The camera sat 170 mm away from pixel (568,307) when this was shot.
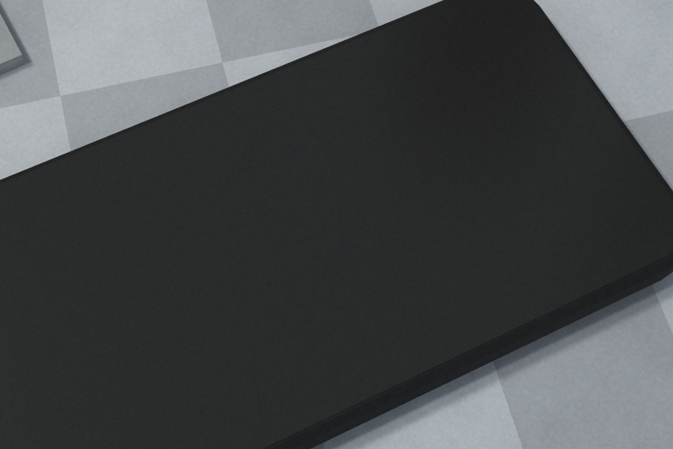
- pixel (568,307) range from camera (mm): 170
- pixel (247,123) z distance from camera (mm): 183
